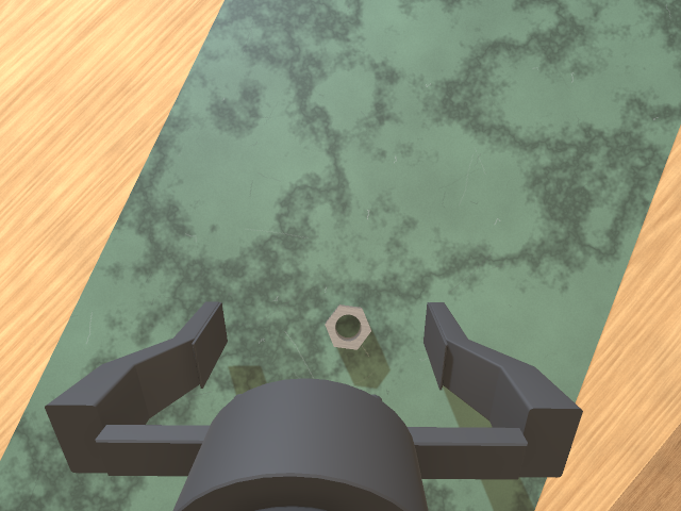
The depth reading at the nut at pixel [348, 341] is 17 centimetres.
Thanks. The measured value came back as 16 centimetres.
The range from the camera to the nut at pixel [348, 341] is 16 centimetres.
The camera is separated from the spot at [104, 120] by 18 centimetres.
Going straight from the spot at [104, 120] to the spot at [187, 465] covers 17 centimetres.
